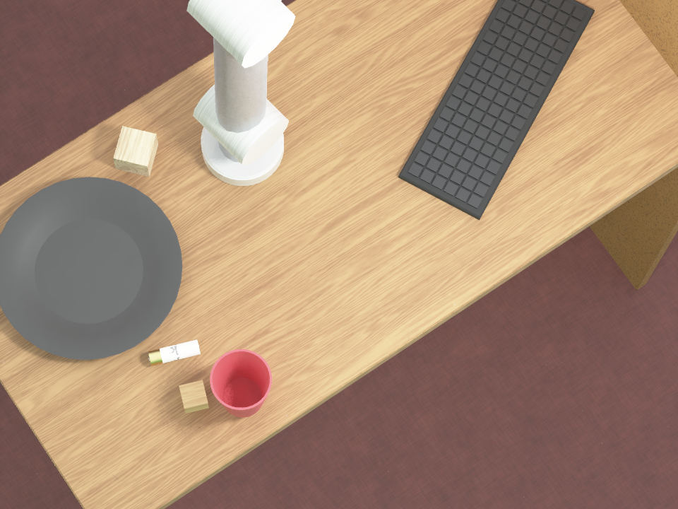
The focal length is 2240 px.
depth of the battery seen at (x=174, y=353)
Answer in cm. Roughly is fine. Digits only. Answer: 309
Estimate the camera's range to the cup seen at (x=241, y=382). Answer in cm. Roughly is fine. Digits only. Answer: 310
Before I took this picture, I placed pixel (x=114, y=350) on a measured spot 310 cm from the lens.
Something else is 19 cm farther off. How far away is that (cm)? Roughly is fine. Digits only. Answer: 329
